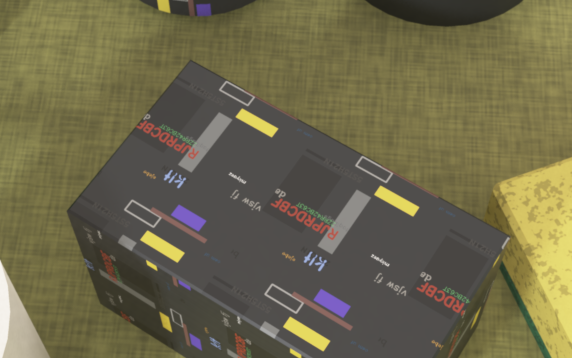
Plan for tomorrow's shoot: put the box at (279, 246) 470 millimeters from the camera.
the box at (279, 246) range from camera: 356 millimeters
